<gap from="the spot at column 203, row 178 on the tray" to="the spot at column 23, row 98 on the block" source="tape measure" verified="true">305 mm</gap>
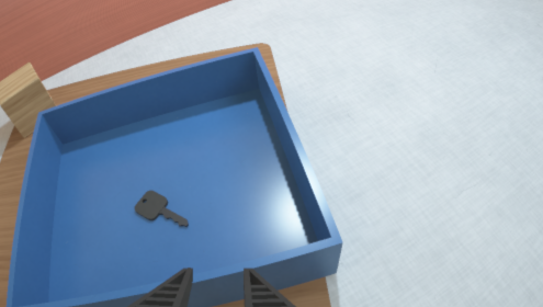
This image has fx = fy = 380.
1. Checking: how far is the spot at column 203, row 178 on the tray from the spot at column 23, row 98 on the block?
305 mm
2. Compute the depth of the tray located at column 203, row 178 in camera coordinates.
approx. 406 mm
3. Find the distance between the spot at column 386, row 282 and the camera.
approx. 320 mm
